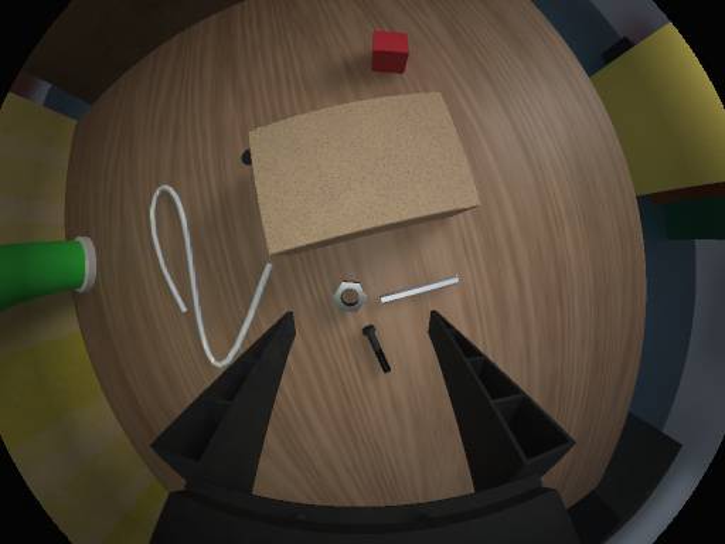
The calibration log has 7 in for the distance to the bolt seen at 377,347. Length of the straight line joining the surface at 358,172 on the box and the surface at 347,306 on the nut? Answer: 3.6 in
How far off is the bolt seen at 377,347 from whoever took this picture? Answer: 7 in
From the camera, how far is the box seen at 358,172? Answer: 5.1 in
